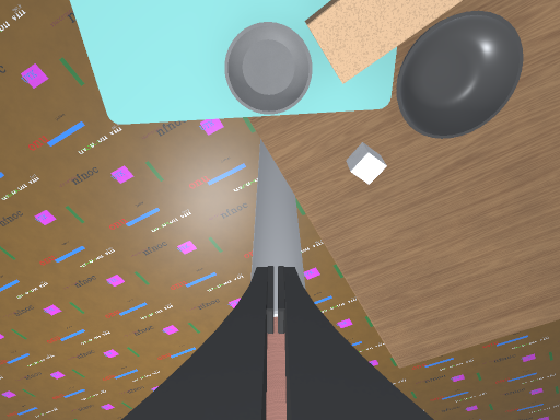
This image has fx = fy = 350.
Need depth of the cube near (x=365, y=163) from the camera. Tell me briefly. Roughly 350 mm from the viewpoint.
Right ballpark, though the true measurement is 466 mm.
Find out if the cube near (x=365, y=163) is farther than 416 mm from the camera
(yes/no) yes
